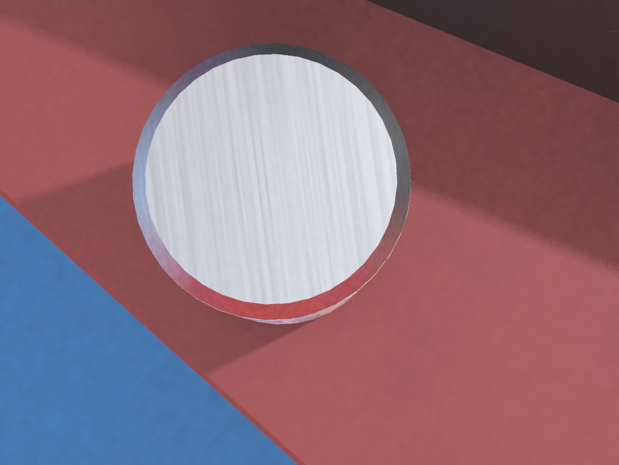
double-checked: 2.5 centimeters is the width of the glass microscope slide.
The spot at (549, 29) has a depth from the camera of 37 centimeters.
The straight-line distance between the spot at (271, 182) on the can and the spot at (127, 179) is 12 centimeters.
